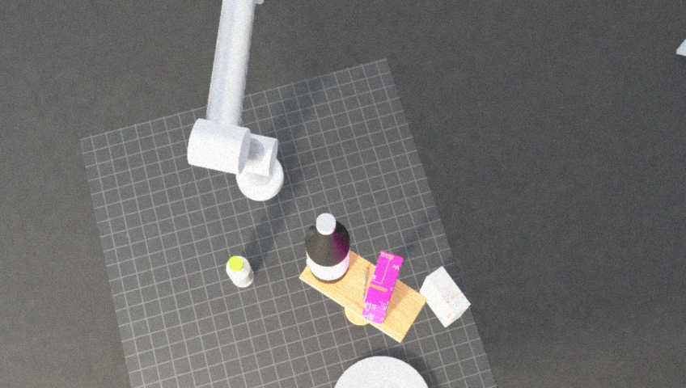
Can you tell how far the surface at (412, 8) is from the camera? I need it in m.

2.87m

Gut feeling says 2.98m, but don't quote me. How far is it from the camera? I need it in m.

2.87m

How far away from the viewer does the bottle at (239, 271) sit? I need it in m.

1.71m

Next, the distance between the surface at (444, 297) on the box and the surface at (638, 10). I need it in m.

1.69m

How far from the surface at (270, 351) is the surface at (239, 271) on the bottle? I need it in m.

0.2m

